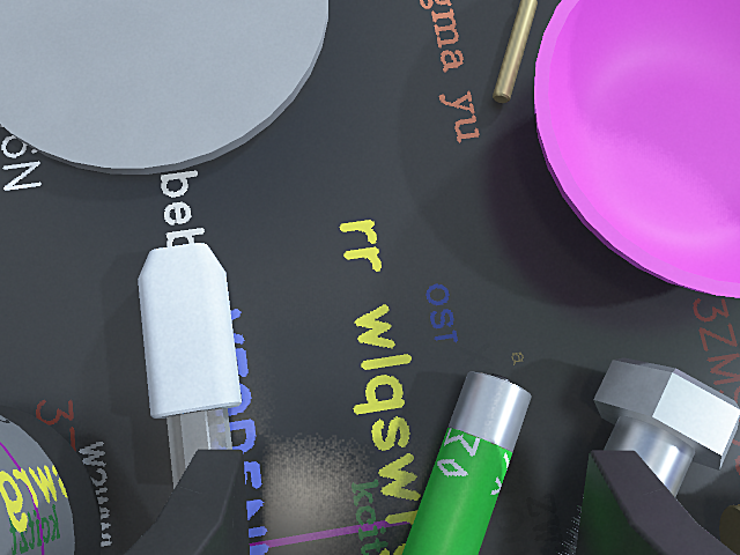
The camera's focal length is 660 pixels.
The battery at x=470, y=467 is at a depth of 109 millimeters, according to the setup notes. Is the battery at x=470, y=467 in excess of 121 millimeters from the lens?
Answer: No.
